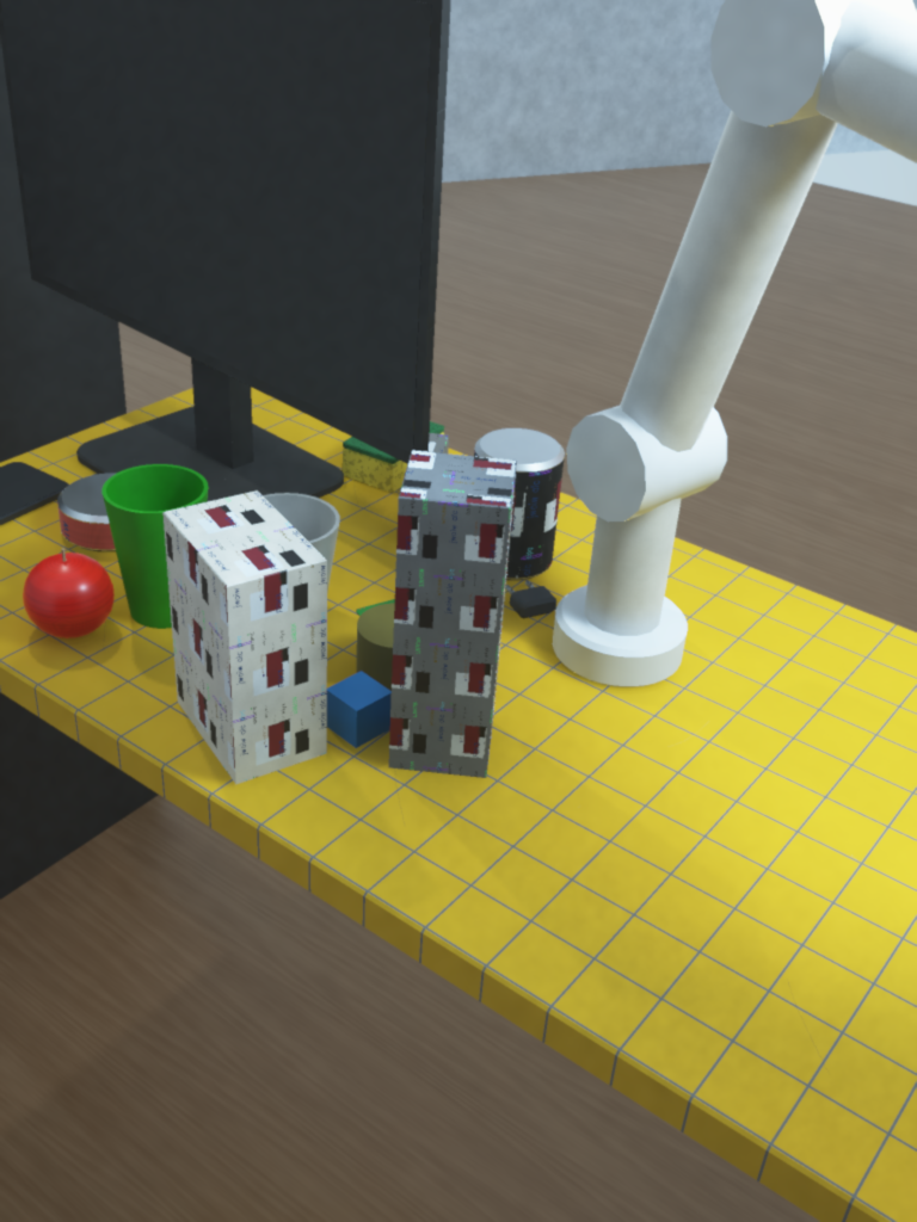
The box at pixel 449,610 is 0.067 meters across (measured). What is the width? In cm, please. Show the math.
Physical size ≈ 6.7 cm (your figure)
There's nothing to calculate: the width is 6.7 cm.
